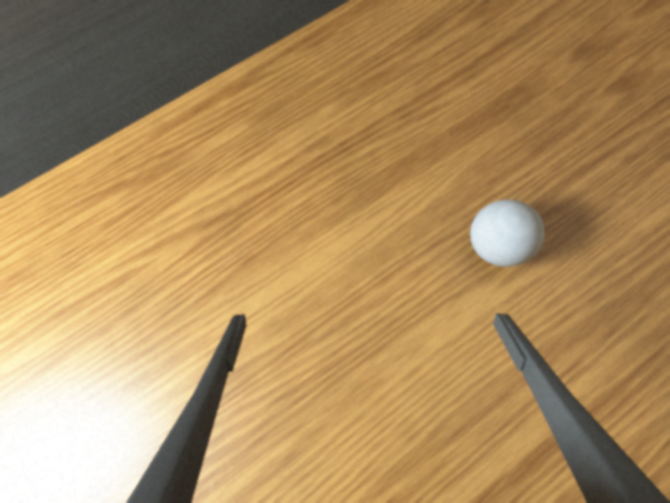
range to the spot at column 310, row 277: 0.345 m
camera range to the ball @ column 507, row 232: 0.287 m
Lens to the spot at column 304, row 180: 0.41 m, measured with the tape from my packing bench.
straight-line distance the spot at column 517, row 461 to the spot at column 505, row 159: 0.287 m
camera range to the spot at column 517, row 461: 0.292 m
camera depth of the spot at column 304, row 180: 0.41 m
